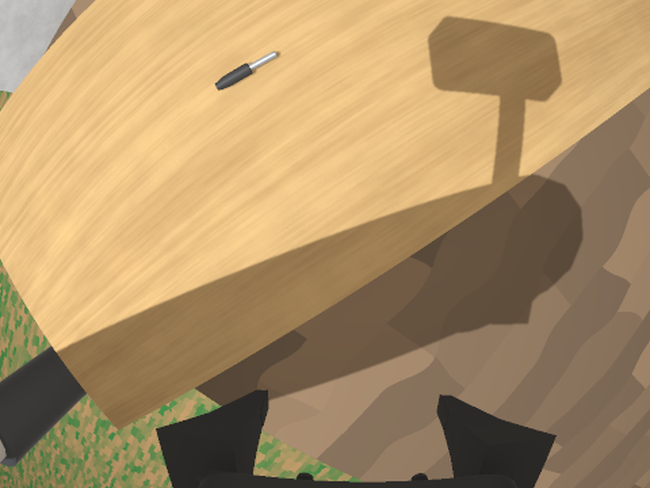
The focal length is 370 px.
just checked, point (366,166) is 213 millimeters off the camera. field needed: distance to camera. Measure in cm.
21.3 cm
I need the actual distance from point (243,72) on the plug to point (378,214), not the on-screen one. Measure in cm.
11.7 cm
